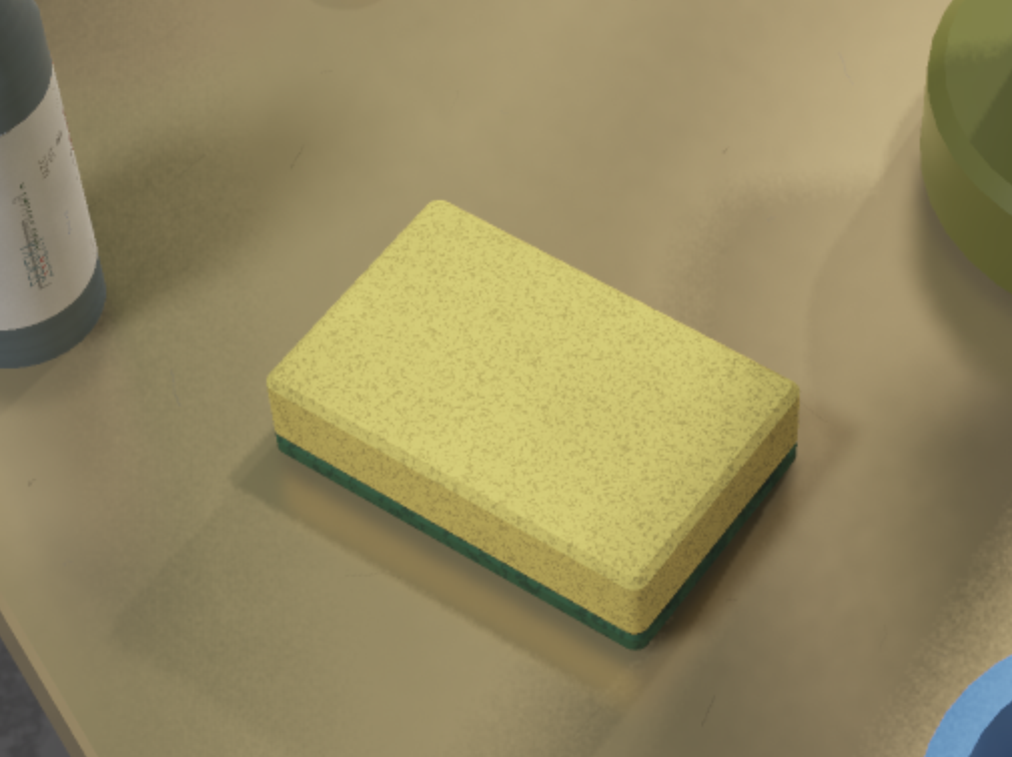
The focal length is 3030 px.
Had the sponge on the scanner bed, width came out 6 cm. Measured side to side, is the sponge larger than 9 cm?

No.

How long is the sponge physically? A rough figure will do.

~9 cm.

